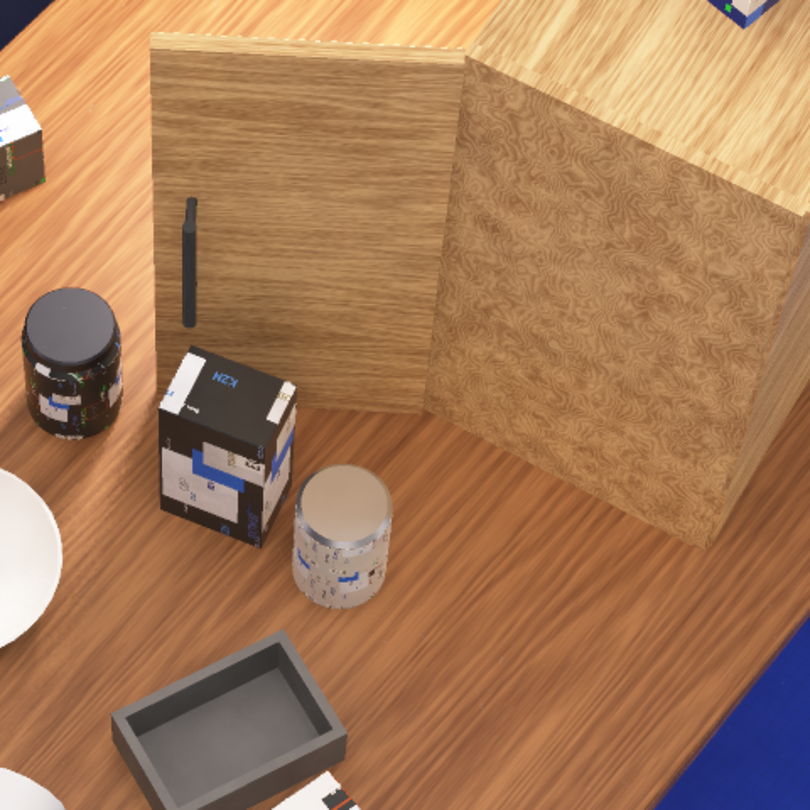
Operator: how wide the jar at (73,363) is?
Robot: 0.08 m.
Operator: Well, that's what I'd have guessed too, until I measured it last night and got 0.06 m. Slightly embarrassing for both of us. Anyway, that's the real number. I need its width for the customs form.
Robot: 0.06 m.
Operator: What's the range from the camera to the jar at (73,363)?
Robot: 1.98 m.
